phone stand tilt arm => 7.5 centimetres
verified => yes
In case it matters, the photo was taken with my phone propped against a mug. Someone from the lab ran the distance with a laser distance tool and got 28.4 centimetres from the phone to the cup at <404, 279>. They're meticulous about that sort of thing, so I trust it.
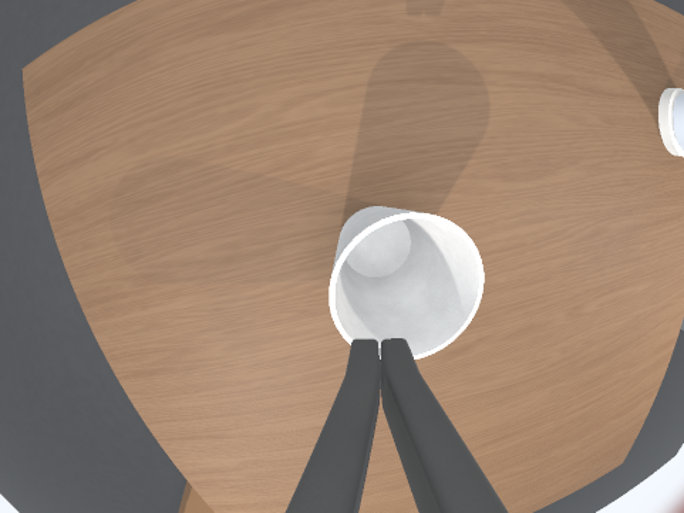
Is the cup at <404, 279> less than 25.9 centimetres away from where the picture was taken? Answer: No.
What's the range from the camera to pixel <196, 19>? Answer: Around 22.1 centimetres.
